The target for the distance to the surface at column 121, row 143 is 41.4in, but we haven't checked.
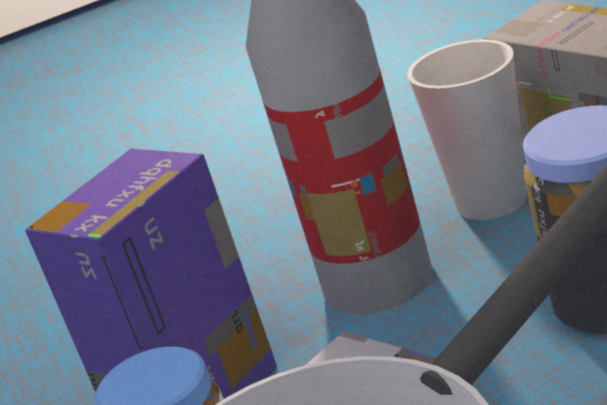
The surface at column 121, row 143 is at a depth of 49.3in.
